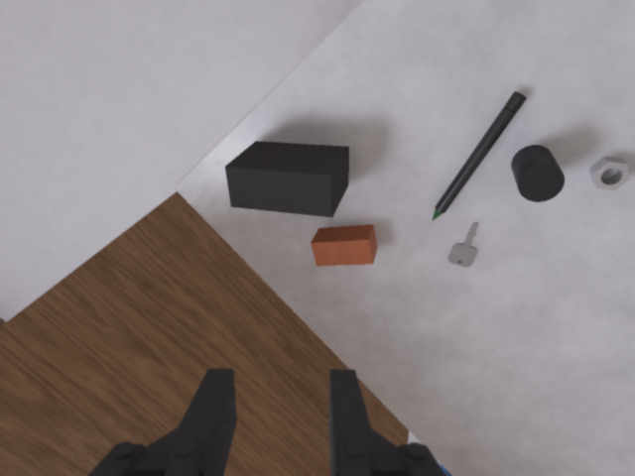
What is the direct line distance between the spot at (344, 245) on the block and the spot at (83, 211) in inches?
57.1 in.

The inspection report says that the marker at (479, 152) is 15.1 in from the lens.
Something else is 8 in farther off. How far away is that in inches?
23.1 in.

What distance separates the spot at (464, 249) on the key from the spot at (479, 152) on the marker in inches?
4.5 in.

